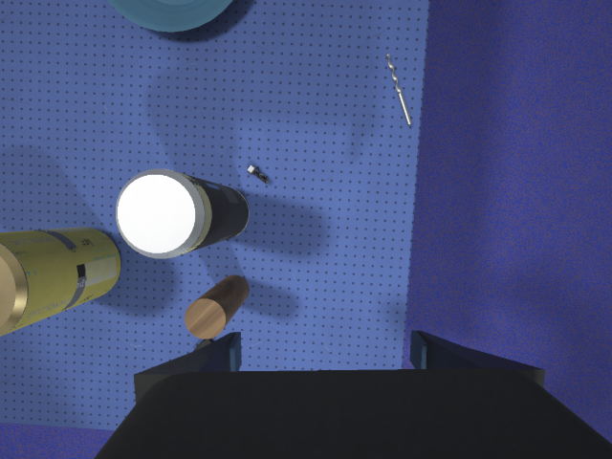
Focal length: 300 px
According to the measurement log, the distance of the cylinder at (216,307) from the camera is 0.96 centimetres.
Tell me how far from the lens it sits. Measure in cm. Roughly 22.7 centimetres. The 0.96 centimetres figure must have the wrong number or unit.
